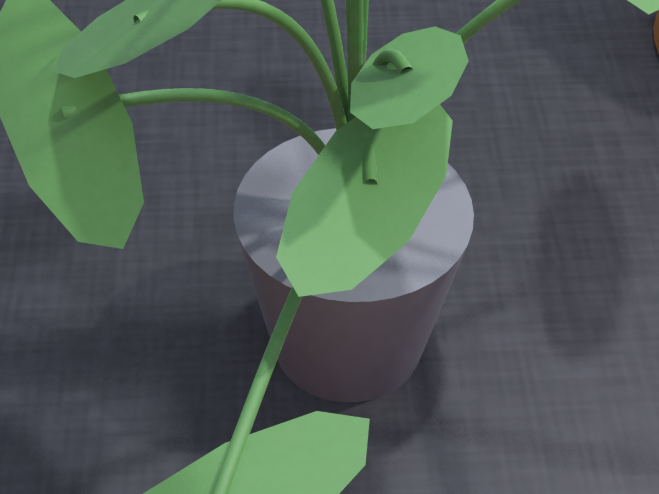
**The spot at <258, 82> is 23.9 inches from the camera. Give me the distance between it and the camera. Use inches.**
23.9 inches

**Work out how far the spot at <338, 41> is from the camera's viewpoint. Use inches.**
roughly 15.4 inches

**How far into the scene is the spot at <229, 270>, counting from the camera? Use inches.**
roughly 20.6 inches

